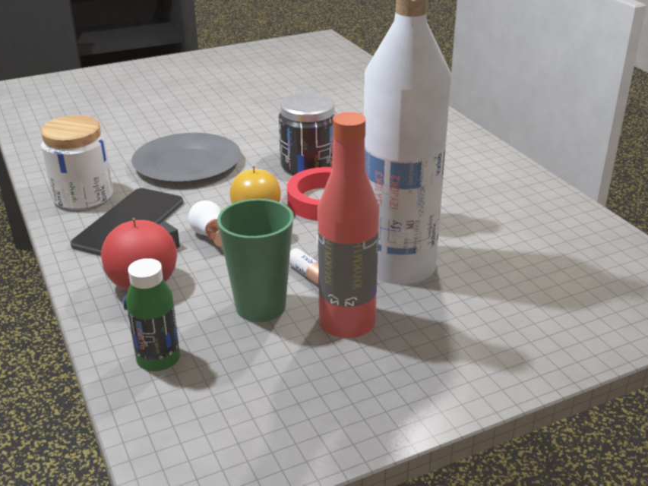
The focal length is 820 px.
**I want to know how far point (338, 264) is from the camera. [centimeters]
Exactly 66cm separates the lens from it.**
66

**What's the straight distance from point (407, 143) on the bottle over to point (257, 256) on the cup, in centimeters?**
15.7

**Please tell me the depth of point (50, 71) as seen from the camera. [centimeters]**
167.4

